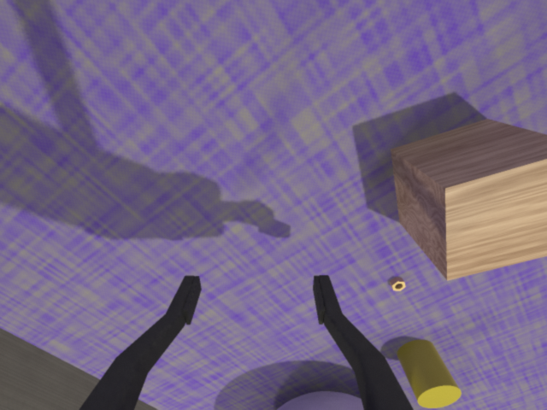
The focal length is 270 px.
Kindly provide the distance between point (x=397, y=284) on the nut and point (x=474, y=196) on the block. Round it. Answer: 5 inches
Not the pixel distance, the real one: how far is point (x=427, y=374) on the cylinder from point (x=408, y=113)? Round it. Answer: 8 inches
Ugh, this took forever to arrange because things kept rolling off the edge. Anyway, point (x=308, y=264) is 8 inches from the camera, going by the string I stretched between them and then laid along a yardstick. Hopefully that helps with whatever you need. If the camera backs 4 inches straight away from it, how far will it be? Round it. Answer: 12 inches
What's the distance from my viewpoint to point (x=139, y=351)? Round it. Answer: 4 inches
